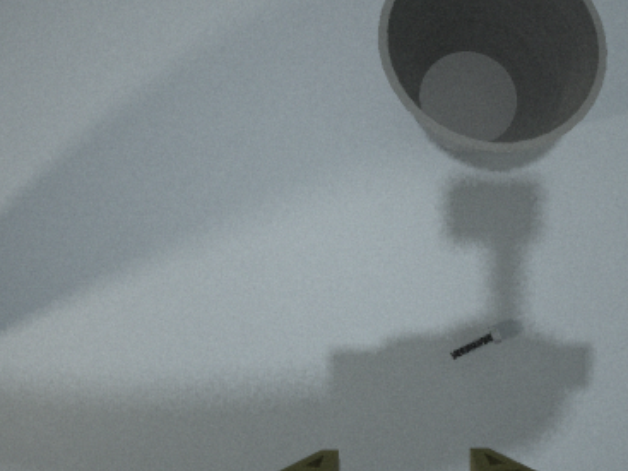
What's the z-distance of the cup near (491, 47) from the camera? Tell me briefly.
Looks like 21.2 cm.
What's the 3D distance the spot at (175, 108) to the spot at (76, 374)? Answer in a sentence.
That's roughly 17 cm.
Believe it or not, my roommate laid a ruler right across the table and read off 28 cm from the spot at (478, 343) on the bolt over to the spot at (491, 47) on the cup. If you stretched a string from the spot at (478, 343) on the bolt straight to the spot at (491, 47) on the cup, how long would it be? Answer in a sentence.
The answer is 28 cm.
